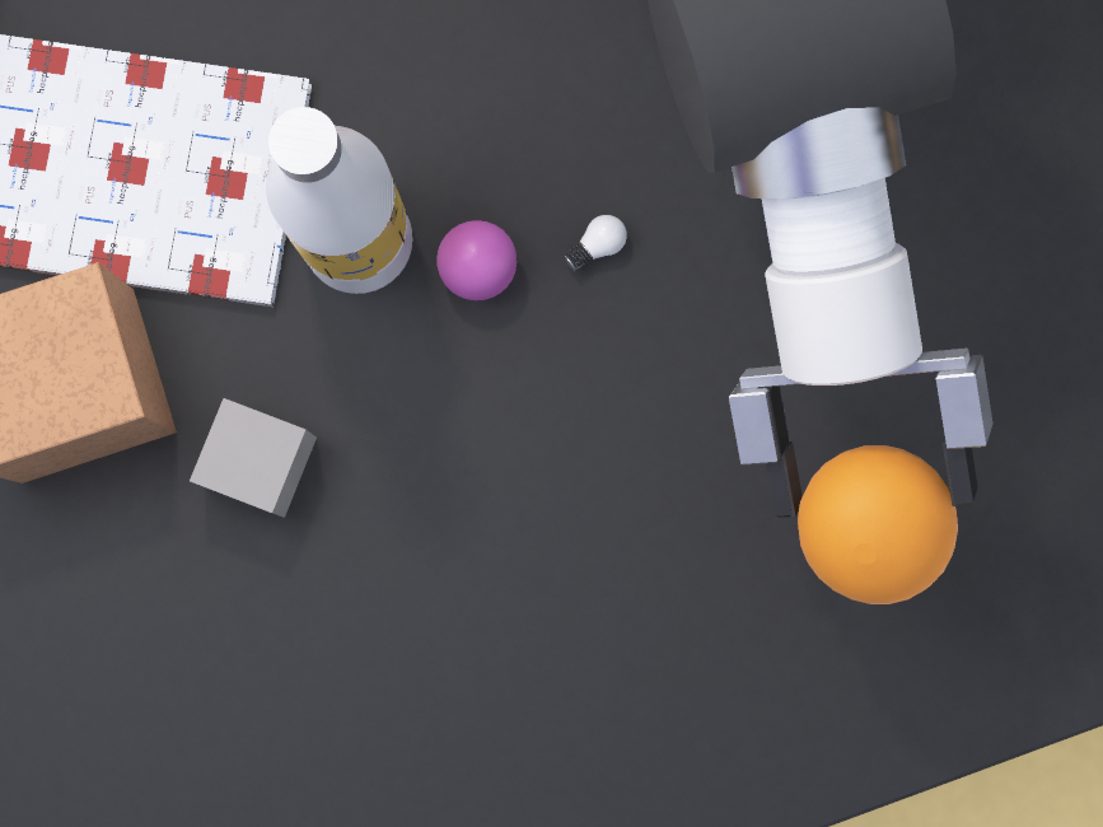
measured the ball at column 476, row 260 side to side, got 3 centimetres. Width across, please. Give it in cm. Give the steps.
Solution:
Real span = 3.0 cm (from the question)
There's nothing to calculate: the width is 3.0 cm.
